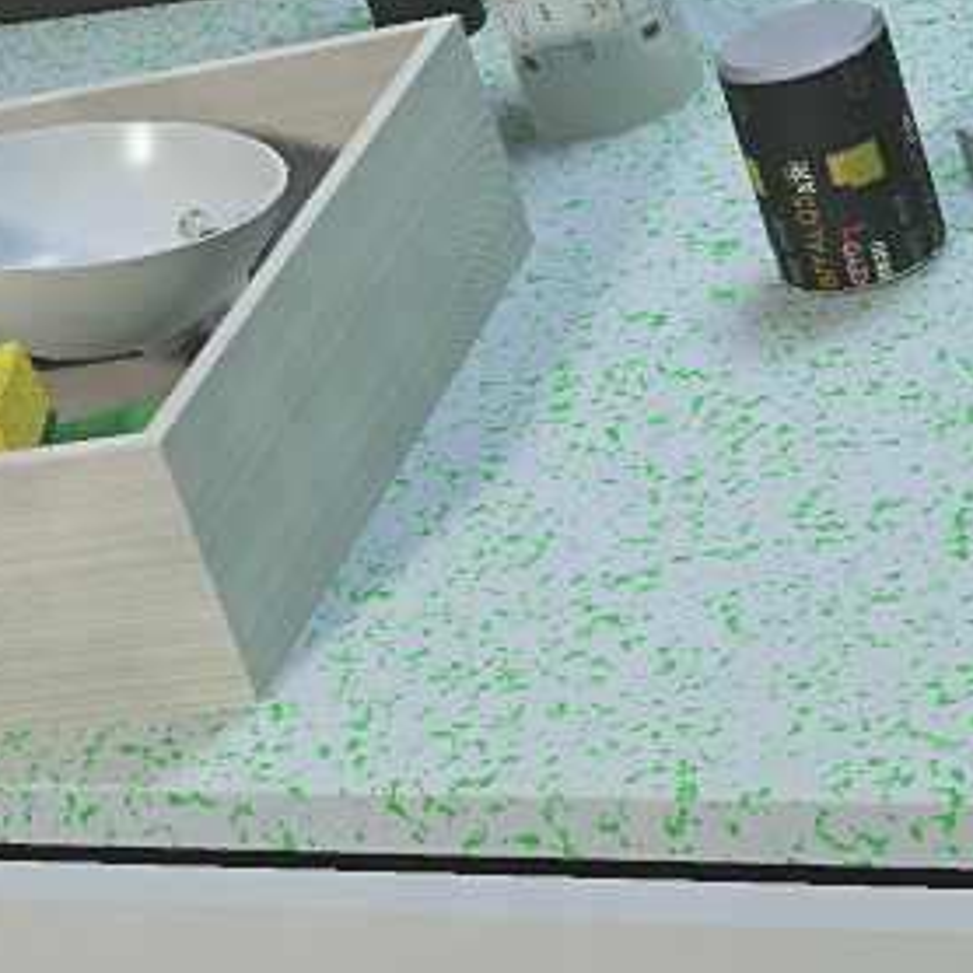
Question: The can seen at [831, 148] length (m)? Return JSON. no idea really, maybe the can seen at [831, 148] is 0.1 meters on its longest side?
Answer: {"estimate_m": 0.13}

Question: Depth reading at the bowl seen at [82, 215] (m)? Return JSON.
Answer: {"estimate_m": 1.91}

